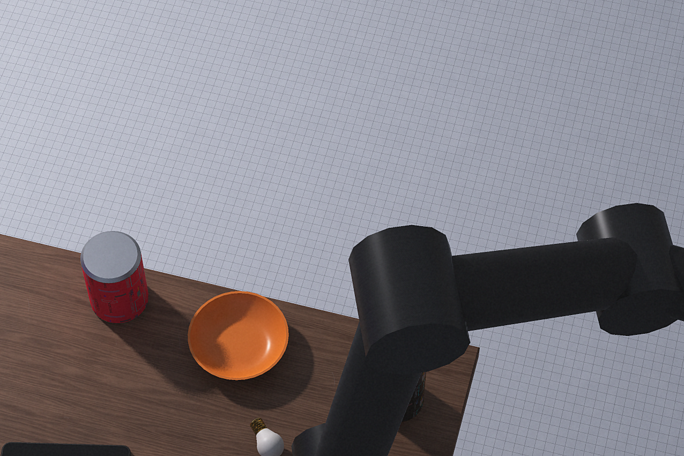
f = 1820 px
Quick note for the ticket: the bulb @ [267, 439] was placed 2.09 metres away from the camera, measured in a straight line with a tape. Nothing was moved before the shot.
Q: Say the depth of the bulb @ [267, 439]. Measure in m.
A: 2.09 metres
